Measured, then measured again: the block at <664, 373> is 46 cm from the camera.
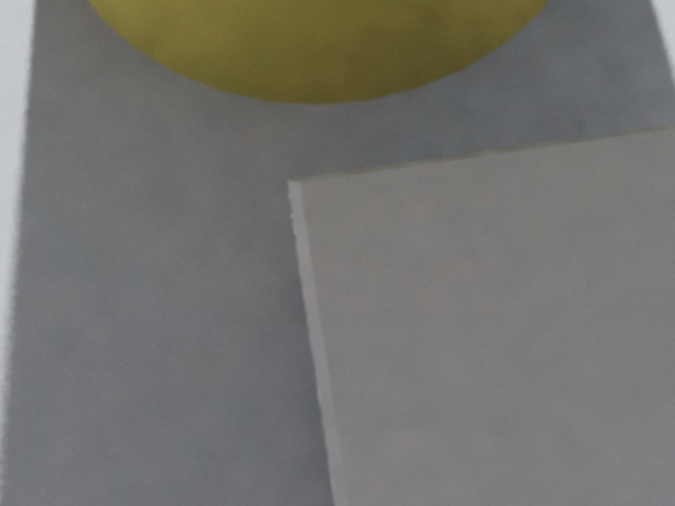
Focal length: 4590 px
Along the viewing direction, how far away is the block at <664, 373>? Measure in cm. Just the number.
46

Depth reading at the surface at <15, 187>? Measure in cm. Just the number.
50.1

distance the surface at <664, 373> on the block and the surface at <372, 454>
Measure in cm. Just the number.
3

